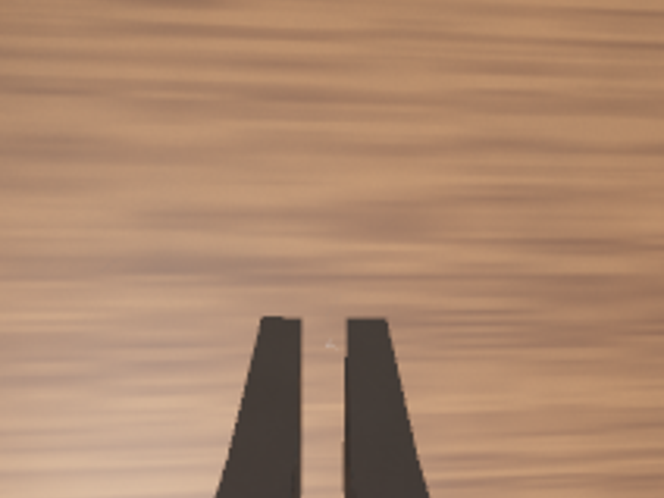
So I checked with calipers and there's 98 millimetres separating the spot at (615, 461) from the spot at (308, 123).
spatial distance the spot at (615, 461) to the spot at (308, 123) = 98 millimetres.
